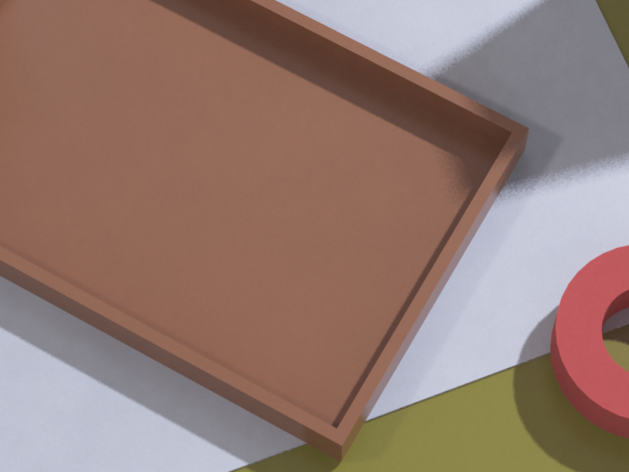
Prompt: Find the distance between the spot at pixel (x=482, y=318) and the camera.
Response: 31.5 inches.

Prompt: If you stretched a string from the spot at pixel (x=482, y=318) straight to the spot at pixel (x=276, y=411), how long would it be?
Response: 3.1 inches.

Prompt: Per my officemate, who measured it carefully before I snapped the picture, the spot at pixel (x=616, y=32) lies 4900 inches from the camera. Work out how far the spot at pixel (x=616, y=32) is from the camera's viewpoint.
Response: I think there's been a mix-up: it looks like 33.2 inches, not 4900 inches.

